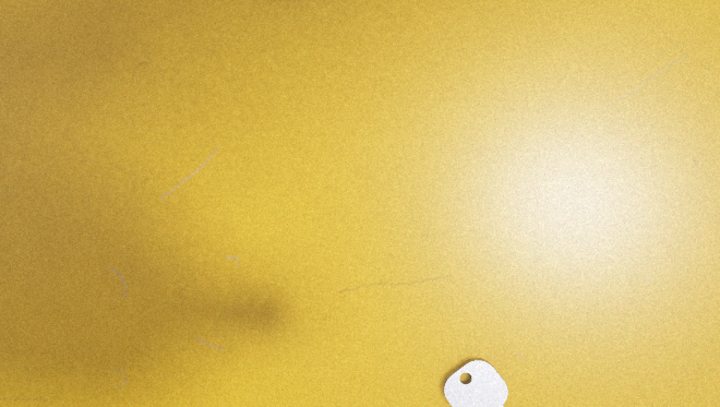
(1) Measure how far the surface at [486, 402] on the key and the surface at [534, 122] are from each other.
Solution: ~9.1 cm
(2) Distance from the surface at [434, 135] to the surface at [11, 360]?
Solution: ~15.5 cm
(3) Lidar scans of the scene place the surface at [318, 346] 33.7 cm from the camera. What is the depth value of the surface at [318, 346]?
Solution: 33.7 cm
